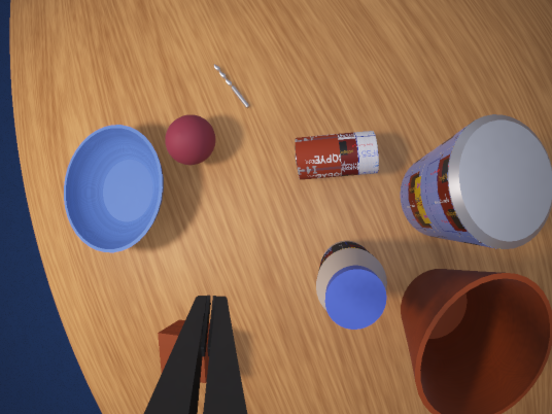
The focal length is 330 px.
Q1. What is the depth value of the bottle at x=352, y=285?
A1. 5.9 in

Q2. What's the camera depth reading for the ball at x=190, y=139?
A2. 9.6 in

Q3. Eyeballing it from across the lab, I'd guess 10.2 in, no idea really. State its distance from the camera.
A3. 9.6 in

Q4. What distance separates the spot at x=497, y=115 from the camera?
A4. 5.3 in

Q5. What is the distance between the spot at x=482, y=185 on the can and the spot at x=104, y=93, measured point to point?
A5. 13.8 in

